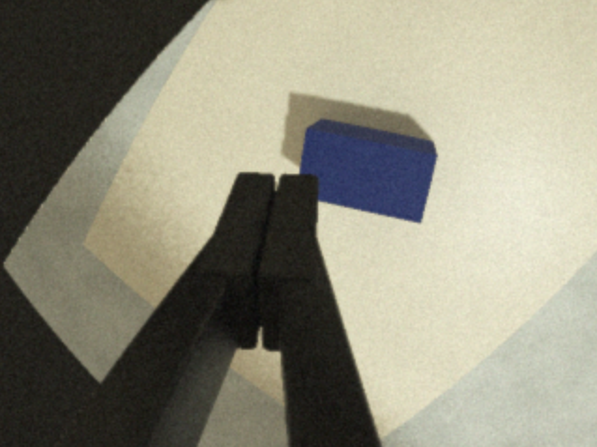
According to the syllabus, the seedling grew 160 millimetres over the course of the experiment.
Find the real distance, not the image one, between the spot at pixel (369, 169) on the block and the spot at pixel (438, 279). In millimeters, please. 106 millimetres
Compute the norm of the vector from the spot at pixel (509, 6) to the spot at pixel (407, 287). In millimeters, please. 195 millimetres
